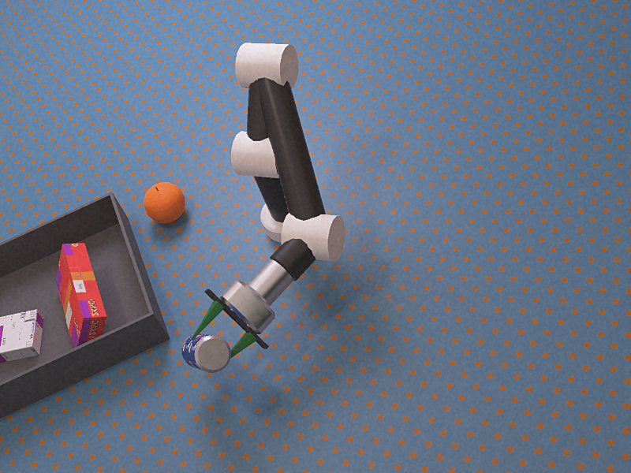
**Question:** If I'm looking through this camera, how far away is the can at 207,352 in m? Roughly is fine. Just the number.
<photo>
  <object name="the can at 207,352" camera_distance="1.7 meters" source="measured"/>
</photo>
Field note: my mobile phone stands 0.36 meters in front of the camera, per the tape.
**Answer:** 1.7

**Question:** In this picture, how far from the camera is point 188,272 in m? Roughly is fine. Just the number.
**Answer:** 2

